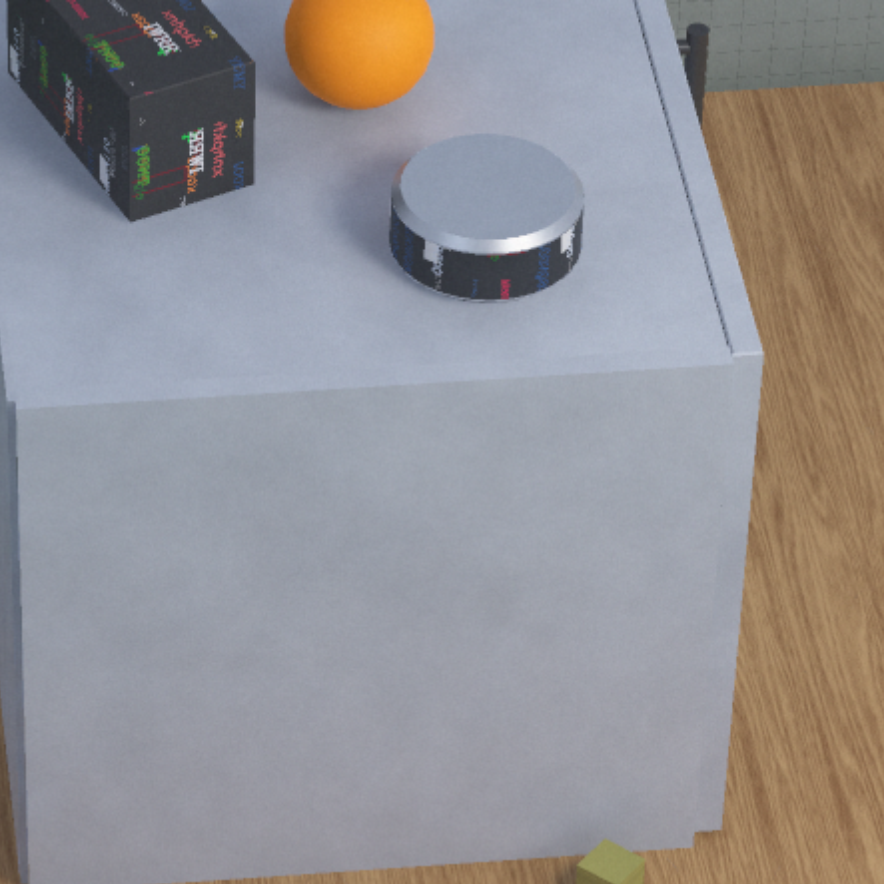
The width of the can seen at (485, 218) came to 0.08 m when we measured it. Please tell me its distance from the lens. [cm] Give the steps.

Real size = 8.0 cm (from the question)
Edge pixels: (390, 218), (581, 218)
Apparent size = 581 - 390 = 191 px
Focal length ≈ 5540 px
Depth = focal length * real size / apparent size = 5540 * 8.0 / 191 = 232.0 cm
